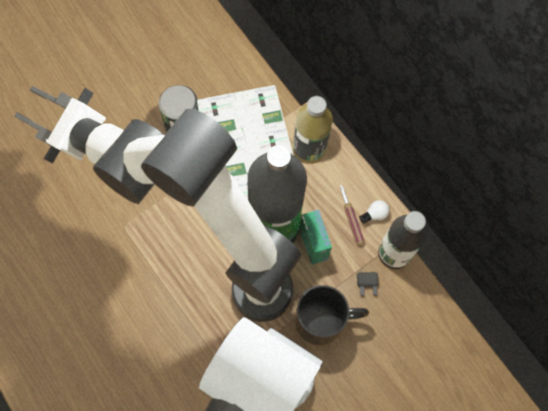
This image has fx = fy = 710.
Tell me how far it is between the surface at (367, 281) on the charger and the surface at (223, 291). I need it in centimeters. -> Around 24.7 cm.
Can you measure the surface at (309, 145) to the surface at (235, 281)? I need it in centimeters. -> Around 30.3 cm.
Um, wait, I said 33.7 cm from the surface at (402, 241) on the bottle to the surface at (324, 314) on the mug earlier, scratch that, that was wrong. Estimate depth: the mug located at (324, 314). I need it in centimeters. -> Around 119.6 cm.
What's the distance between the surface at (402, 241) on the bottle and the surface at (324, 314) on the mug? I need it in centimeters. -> Around 19.4 cm.
